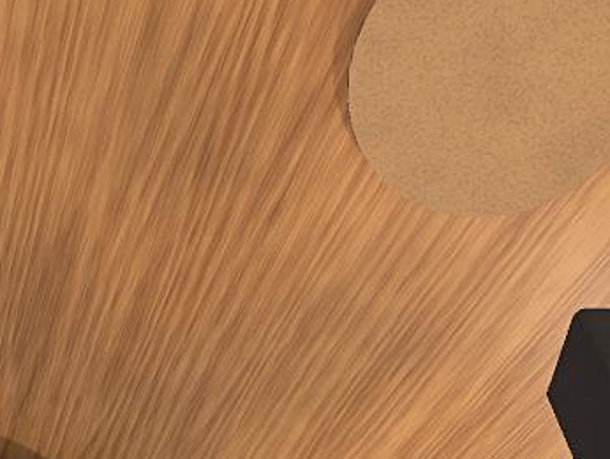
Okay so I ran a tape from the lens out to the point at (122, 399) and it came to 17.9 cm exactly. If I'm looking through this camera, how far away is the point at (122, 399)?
17.9 cm.
